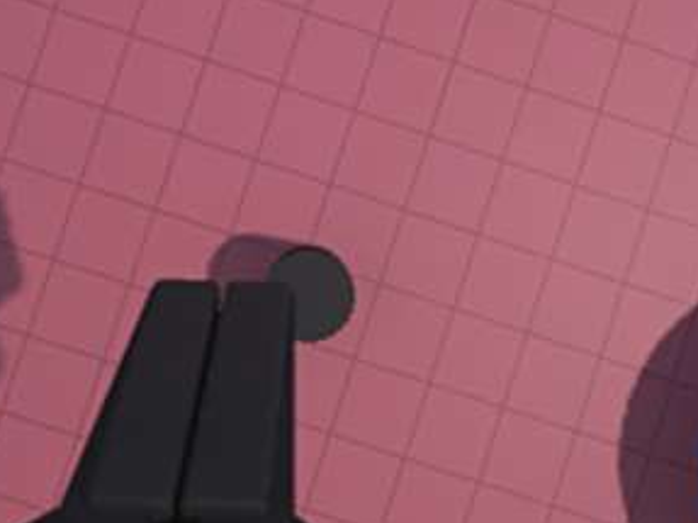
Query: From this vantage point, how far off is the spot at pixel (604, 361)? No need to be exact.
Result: 27cm
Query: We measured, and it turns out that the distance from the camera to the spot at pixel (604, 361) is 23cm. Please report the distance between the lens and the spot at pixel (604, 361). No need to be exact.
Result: 23cm
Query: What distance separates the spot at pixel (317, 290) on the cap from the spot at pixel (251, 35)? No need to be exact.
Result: 6cm
